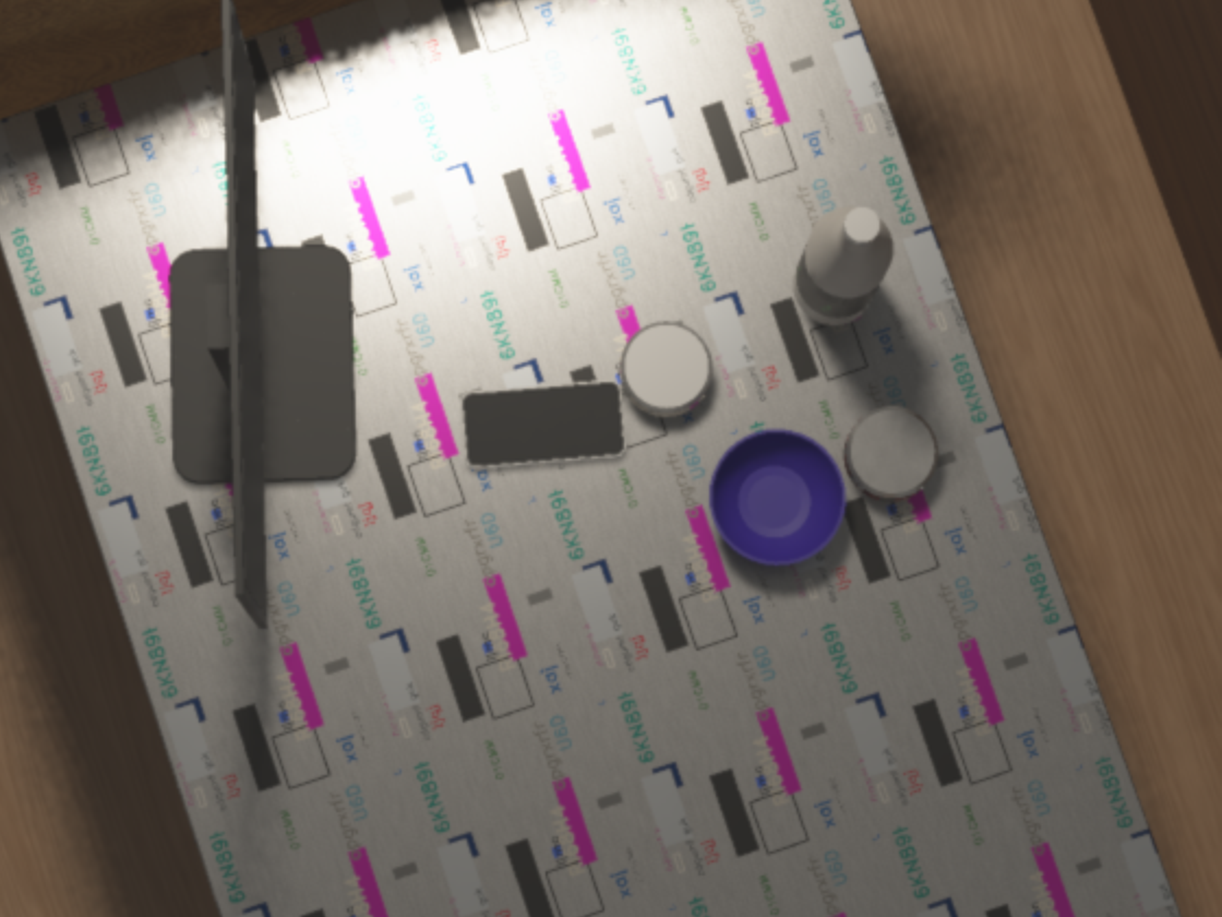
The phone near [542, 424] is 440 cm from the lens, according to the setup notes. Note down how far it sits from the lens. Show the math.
Depth ~ 440.0 cm (your figure)
Answer: 440.0 cm
